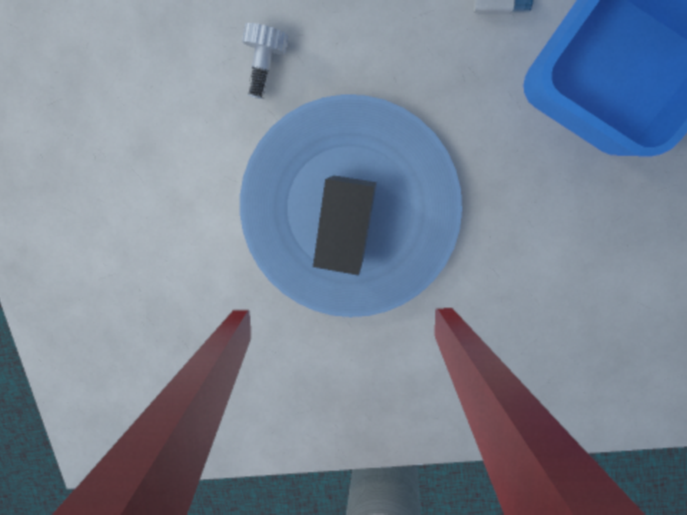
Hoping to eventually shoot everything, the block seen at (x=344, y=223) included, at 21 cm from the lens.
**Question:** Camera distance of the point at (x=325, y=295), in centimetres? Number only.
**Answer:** 45

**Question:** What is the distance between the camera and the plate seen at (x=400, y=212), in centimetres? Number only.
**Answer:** 43

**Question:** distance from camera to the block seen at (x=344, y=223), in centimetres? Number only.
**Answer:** 38.4

